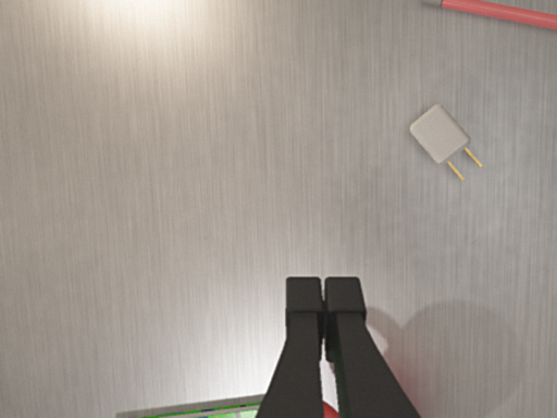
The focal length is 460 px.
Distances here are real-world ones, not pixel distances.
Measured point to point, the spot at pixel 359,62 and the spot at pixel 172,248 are 20 centimetres apart.
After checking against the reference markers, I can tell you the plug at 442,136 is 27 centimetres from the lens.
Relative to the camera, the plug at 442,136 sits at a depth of 27 centimetres.
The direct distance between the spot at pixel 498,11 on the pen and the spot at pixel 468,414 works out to 26 centimetres.
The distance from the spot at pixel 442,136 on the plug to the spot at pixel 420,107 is 4 centimetres.
